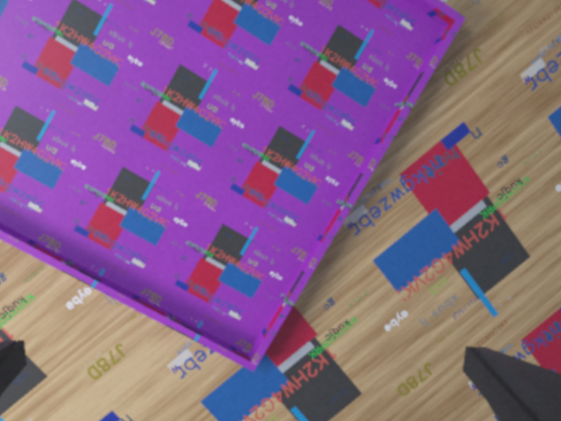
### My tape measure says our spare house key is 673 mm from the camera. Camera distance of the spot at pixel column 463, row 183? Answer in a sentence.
I'd say 378 mm.

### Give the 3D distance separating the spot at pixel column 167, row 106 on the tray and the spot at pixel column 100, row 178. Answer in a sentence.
That's roughly 62 mm.

